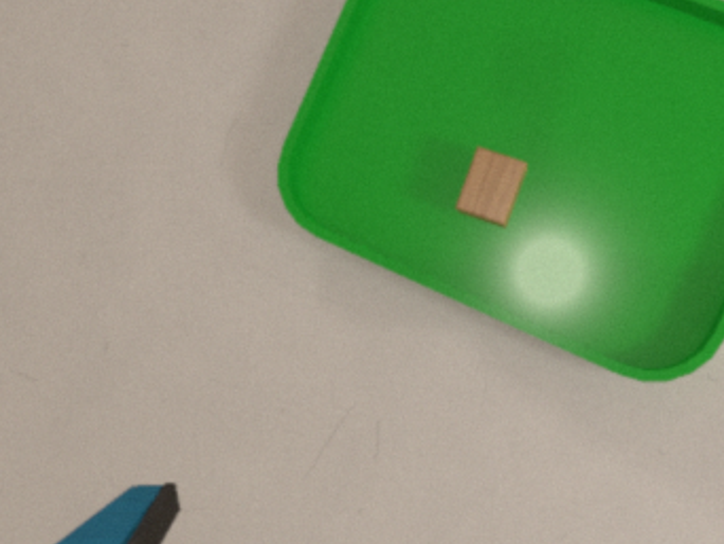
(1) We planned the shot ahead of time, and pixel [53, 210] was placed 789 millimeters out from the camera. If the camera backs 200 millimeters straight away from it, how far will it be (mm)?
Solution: 989 millimeters
